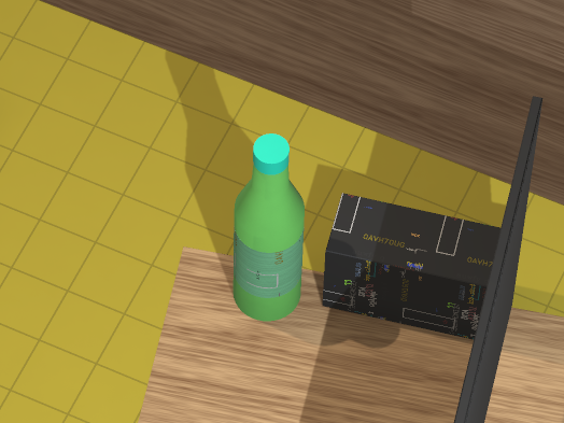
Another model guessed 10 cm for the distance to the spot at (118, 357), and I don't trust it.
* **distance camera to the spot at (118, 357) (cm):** 304
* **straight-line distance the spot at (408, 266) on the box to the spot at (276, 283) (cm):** 12
